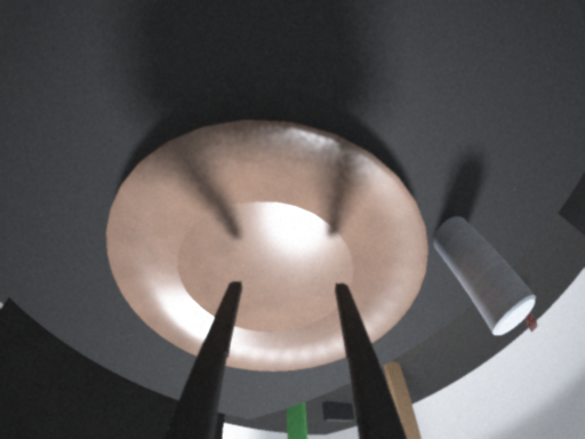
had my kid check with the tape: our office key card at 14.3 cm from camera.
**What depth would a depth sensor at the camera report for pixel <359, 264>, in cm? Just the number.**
14.6

